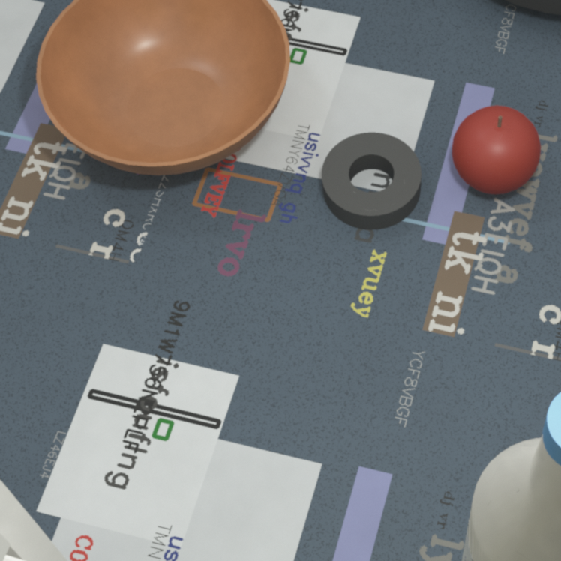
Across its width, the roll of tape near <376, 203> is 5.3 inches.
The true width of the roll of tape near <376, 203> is 5.3 inches.
